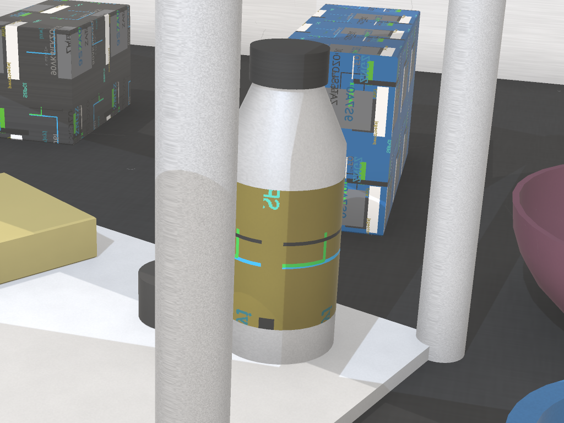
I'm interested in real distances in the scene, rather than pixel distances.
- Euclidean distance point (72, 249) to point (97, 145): 22 cm
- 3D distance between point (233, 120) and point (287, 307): 15.3 cm
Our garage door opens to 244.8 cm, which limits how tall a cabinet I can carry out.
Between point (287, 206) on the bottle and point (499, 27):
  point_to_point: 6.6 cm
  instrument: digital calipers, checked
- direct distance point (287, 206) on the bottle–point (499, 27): 6.6 cm
